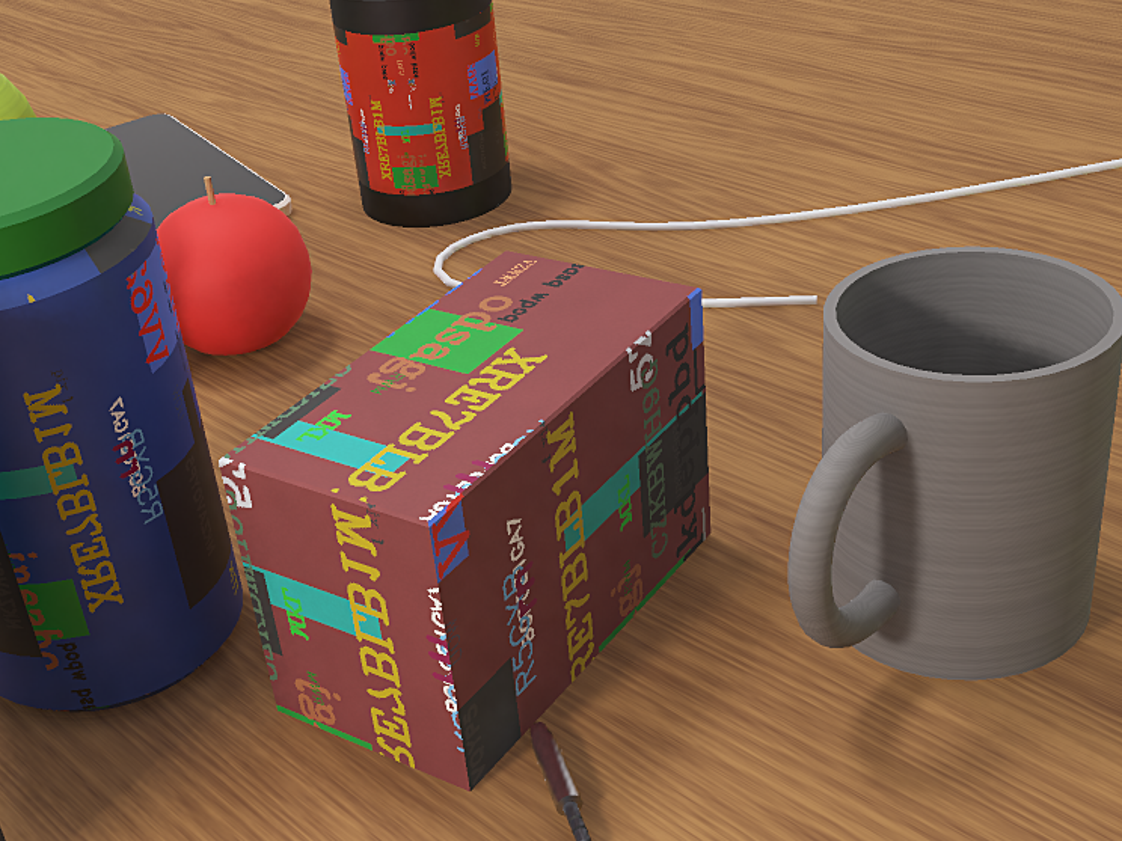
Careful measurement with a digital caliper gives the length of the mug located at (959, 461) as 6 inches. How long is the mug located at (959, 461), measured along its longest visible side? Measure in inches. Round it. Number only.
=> 6
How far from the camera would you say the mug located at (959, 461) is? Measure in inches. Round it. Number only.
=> 20
